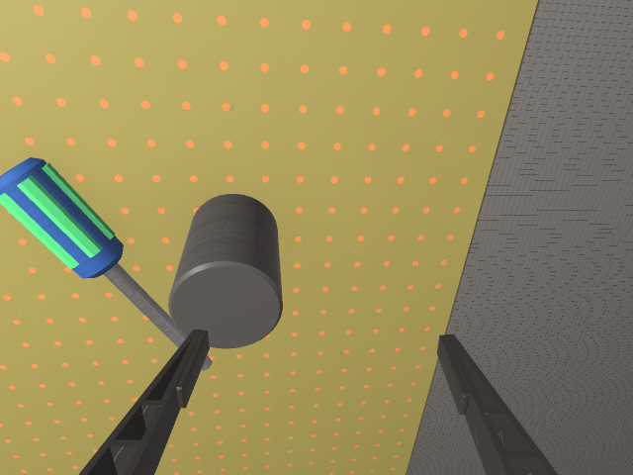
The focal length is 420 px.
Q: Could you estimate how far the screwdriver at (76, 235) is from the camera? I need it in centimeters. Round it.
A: The camera is 17 cm from the screwdriver at (76, 235).
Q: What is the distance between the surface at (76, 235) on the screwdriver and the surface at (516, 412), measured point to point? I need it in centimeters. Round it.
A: approx 211 cm
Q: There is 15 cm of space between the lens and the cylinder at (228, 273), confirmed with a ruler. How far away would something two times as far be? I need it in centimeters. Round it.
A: That comes to 30 cm.
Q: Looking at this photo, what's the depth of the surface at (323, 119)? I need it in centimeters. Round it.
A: Depth: 19 cm.
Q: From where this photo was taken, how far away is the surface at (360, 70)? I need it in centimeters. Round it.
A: 18 cm from the camera.
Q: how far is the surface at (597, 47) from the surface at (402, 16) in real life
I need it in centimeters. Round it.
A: 128 cm
